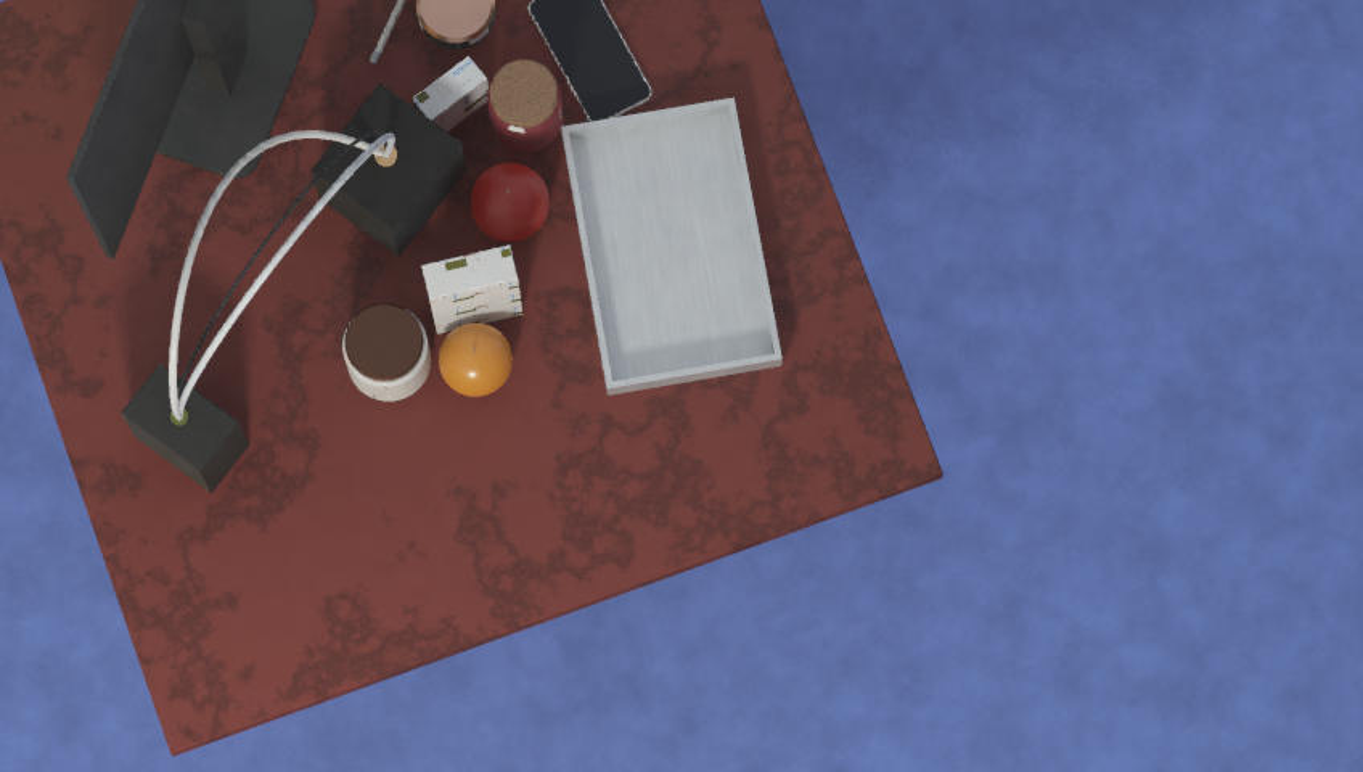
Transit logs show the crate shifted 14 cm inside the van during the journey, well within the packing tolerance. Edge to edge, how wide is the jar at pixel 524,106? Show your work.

Distance: about 467.4 cm
Endpoints: (489, 106), (561, 106)
Size in the image = 561 - 489 = 72 px
Focal length: about 4440 px
True size = distance * size in the image / focal length = 467.4 * 72 / 4440 = 7.6 cm
